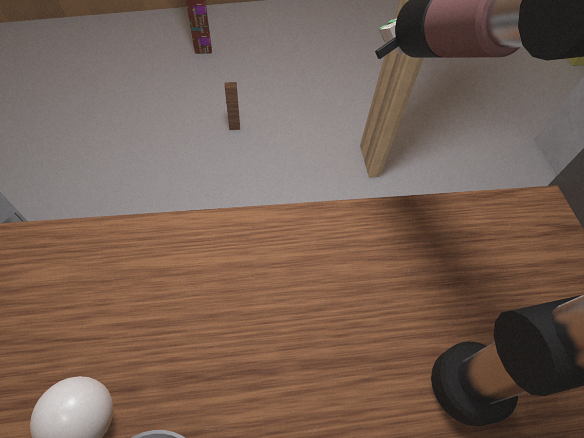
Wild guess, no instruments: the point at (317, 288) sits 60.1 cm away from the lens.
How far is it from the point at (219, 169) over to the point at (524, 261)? 136.8 cm
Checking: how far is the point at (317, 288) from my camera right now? 48.2 cm
